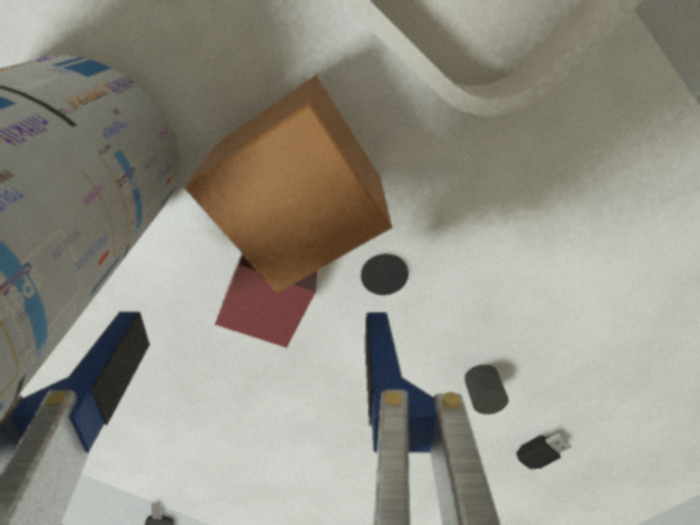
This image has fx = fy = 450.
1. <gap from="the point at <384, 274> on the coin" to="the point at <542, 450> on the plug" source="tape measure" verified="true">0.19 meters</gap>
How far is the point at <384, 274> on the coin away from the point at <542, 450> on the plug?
0.19 meters
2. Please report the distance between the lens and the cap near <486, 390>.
~0.27 meters
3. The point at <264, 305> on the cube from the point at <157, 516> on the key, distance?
~0.27 meters
